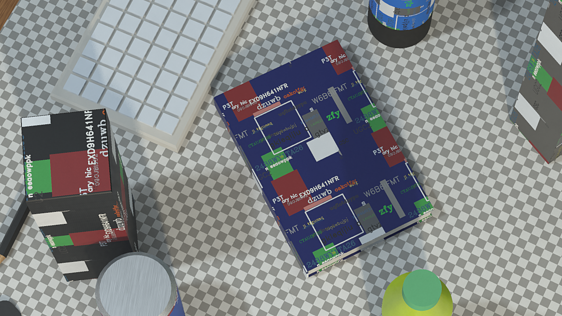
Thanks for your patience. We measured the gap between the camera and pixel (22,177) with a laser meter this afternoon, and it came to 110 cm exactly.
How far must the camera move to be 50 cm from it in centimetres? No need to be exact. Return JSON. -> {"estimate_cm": 60}
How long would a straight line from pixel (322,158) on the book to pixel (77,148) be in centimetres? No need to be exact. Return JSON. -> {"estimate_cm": 22}
